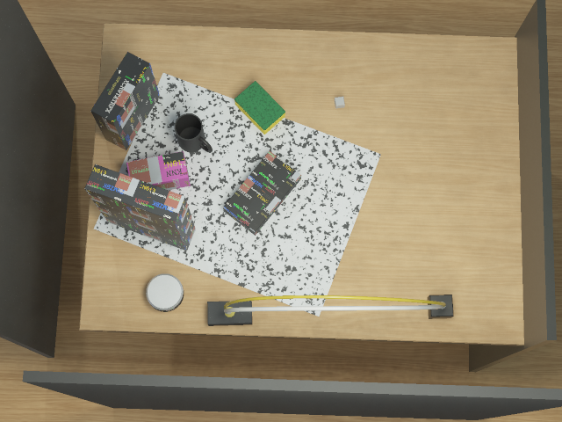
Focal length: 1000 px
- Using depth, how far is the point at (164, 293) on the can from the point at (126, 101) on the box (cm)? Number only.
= 44
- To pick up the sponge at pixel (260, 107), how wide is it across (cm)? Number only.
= 7
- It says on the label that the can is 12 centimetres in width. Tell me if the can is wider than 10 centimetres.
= Yes
